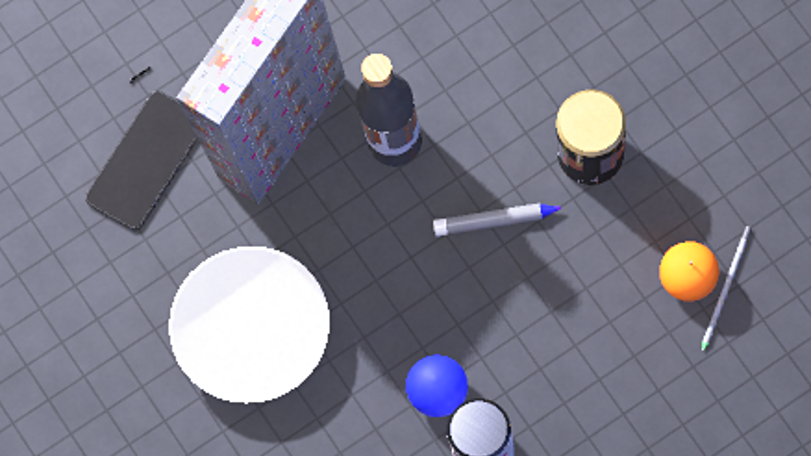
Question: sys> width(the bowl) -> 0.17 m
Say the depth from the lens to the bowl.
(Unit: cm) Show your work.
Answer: Real size = 17.0 cm, as given
Edge pixels: (171, 324), (328, 324)
Size in the image = 328 - 171 = 157 px
Focal length ≈ 2220 px
Distance = focal length · real size / size in the image = 2220 · 17.0 / 157 = 240.4 cm
